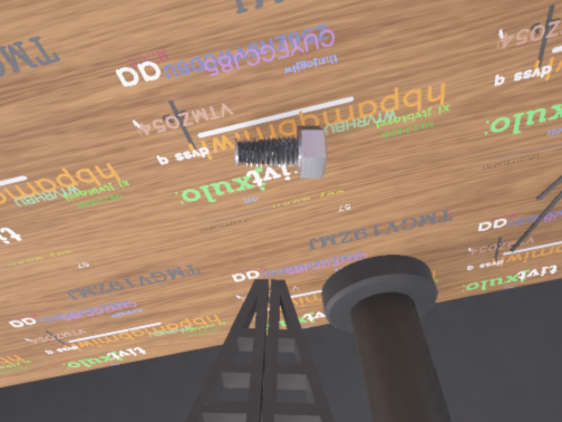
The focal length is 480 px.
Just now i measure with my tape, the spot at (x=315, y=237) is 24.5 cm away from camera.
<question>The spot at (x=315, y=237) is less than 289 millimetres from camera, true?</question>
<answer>yes</answer>
